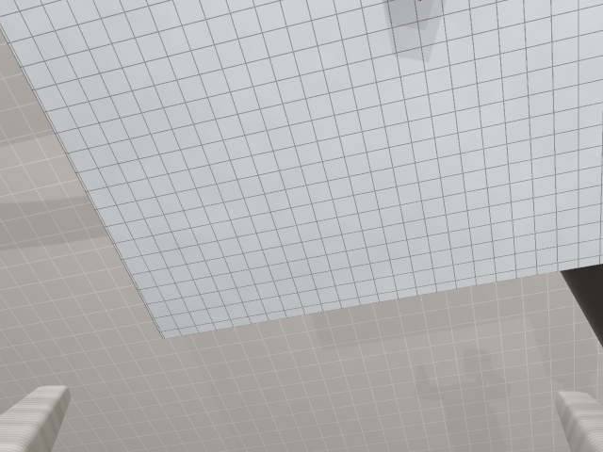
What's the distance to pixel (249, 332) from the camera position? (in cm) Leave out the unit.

129.1

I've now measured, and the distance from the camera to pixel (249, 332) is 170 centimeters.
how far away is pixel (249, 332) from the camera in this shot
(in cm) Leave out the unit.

170

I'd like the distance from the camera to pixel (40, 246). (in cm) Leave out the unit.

156.2

